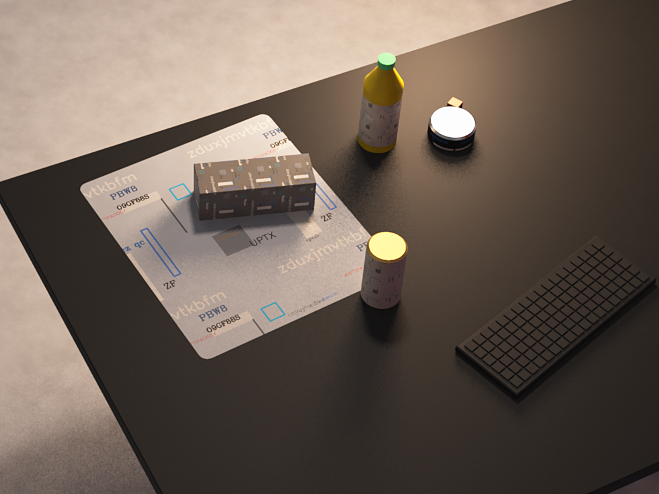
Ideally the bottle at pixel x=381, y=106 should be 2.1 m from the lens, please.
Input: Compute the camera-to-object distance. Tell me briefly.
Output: Approximately 2.84 m.
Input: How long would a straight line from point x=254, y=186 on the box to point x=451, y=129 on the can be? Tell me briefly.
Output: approx 0.4 m
